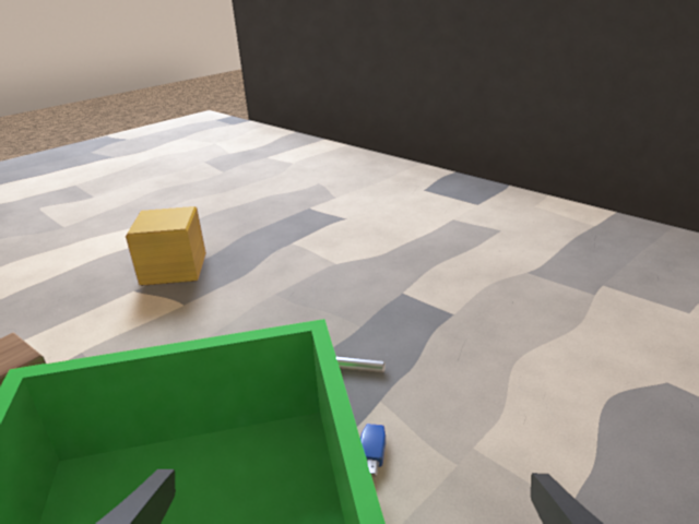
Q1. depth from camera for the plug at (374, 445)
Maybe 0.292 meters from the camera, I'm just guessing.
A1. 0.245 meters.

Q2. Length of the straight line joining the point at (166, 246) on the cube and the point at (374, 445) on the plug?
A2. 0.212 meters.

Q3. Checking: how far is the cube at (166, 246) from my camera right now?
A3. 0.378 meters.

